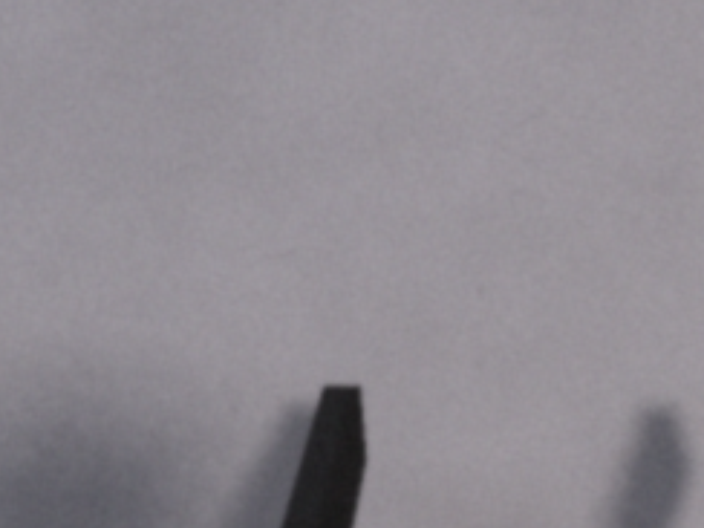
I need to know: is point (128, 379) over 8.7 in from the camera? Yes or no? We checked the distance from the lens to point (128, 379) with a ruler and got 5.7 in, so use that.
No
